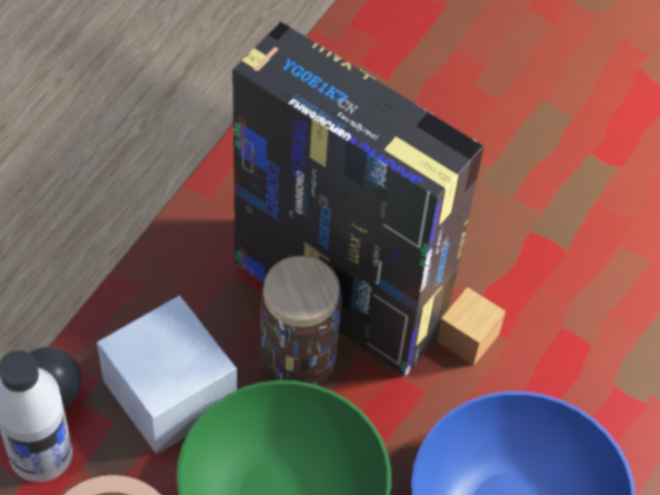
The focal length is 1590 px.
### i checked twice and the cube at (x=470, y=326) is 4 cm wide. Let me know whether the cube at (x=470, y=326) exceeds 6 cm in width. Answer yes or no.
No.

